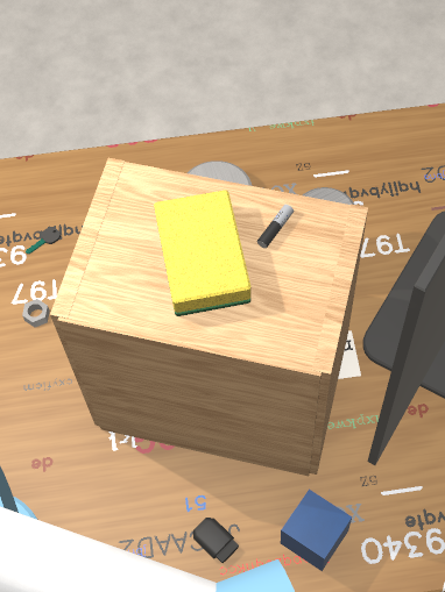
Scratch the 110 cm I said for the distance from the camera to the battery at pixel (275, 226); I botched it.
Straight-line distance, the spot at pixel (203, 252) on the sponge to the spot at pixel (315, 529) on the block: 30.3 cm.
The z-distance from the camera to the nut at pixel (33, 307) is 114.2 cm.
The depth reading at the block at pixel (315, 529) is 96.6 cm.
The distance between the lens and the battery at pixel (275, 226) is 88 cm.
